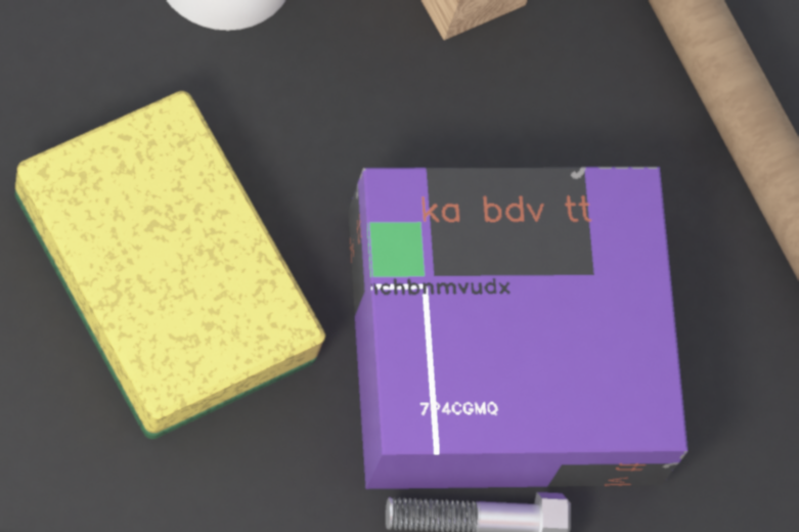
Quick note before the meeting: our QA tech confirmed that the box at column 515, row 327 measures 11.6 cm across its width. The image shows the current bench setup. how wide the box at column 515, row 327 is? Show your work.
Real size = 11.6 cm (given)
So the width is 11.6 cm.
